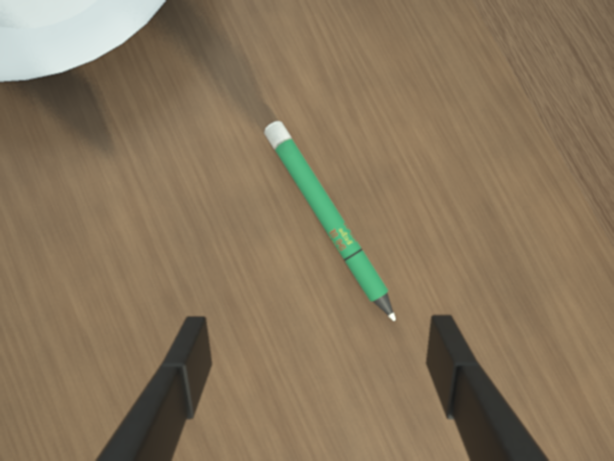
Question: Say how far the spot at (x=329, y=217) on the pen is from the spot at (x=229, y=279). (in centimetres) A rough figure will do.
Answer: 6

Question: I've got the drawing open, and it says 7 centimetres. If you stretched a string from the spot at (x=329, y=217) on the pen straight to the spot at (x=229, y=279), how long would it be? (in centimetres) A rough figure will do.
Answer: 7

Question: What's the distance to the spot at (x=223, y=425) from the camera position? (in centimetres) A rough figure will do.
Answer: 22

